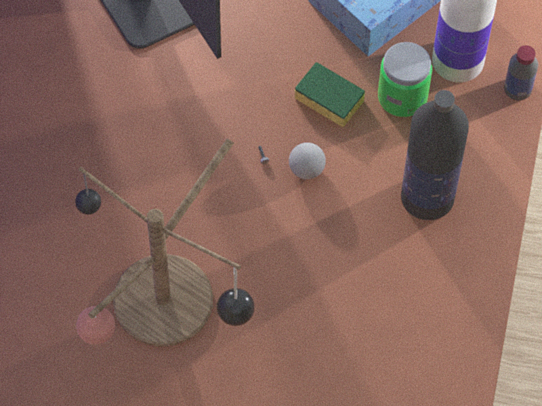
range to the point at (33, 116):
318 centimeters
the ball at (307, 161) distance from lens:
309 centimeters
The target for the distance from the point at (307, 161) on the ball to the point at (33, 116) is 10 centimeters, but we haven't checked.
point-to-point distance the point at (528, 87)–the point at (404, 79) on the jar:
23 centimeters
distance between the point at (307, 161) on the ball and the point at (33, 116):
47 centimeters
